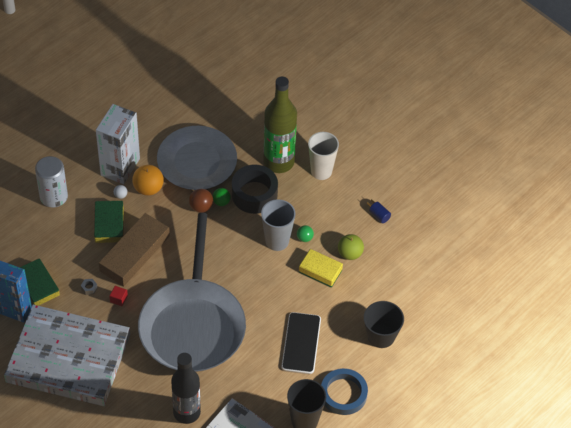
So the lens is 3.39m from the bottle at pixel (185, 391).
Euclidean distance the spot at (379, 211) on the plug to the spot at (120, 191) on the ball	0.61m
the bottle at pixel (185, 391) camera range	3.39m
